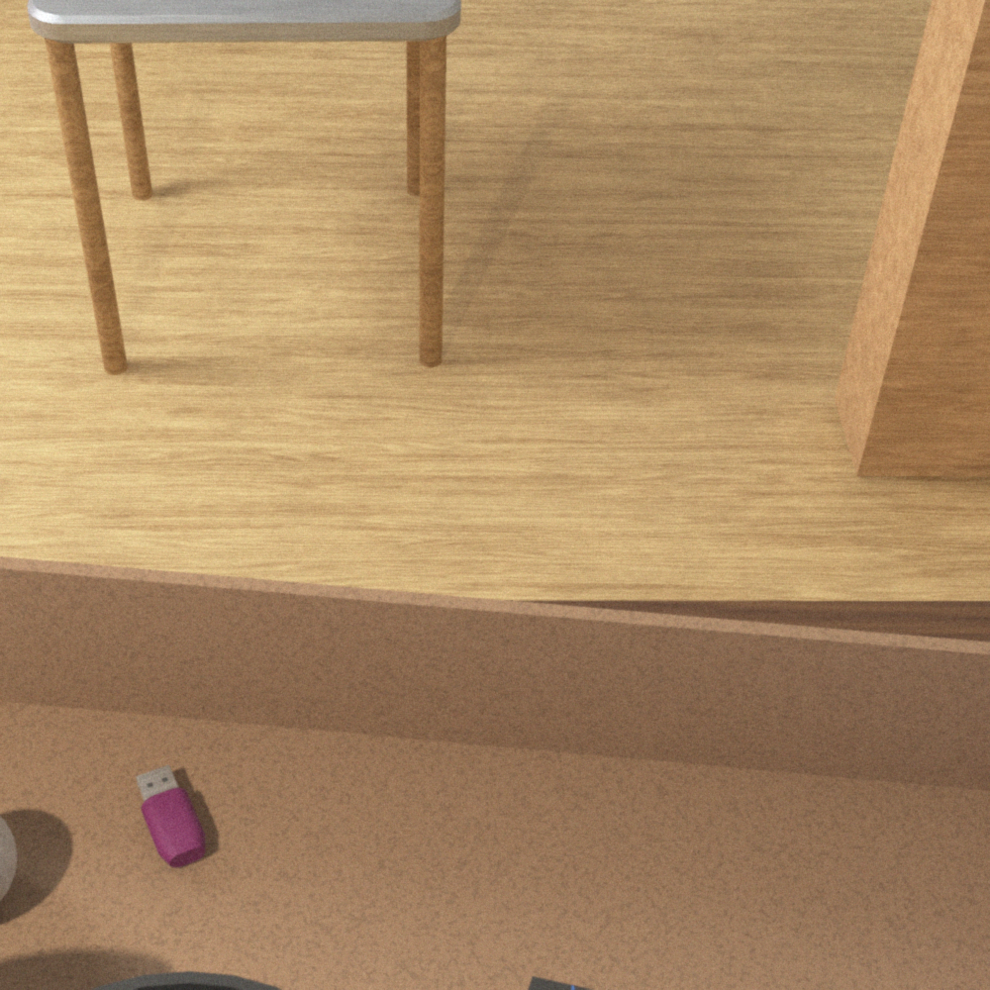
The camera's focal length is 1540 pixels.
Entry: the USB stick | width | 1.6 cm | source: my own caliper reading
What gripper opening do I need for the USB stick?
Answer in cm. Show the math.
Physical size ≈ 1.6 cm (as stated)
Answer: 1.6 cm
